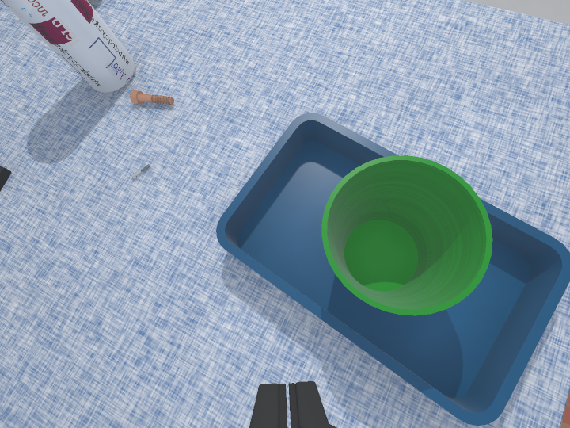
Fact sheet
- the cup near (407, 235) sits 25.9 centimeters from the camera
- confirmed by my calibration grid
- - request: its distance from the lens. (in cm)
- Depth: 25.9 centimetres.
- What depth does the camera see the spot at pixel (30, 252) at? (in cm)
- Depth: 30.6 centimetres.
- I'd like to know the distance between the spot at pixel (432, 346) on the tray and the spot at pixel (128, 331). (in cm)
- I get 24.2 centimetres.
